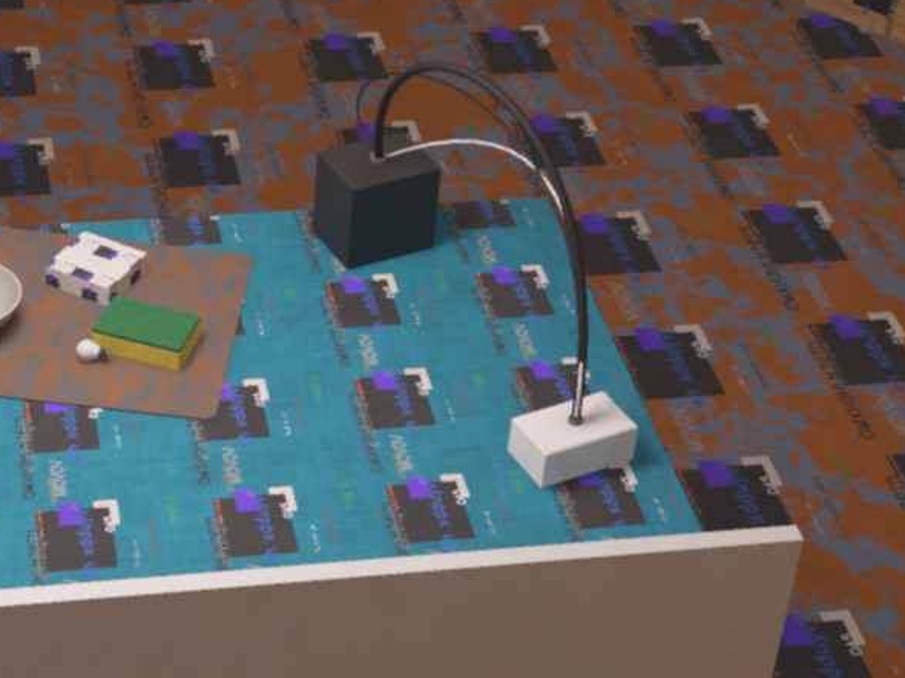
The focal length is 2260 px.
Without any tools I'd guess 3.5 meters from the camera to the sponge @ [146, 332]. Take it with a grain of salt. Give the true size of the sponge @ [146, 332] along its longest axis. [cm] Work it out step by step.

Distance ≈ 251.8 cm
Endpoints: (97, 321), (195, 344)
Size in the image = √((195 − 97)² + (344 − 321)²) = 101 px
True size = distance × size in the image ÷ focal length = 251.8 × 101 ÷ 2260 = 11.3 cm
